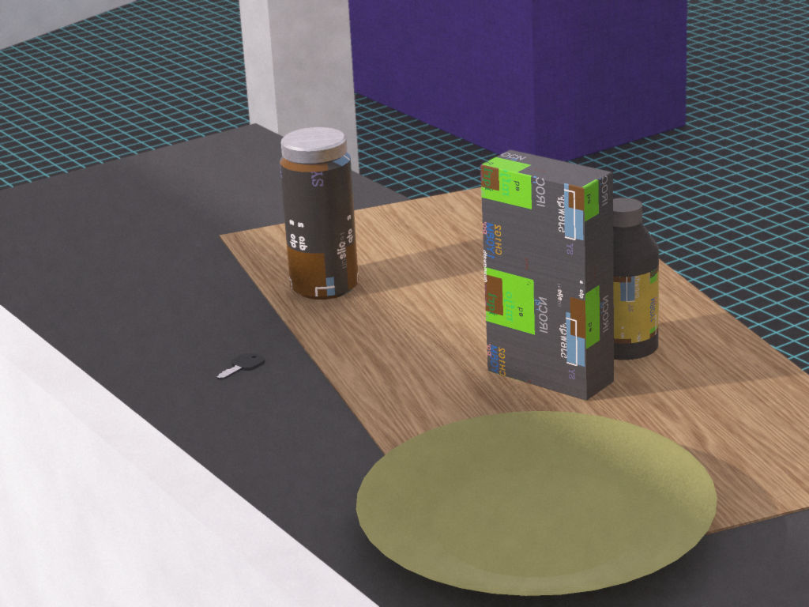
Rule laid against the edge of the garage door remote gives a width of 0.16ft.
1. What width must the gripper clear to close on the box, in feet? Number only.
0.3
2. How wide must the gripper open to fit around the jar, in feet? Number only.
0.2
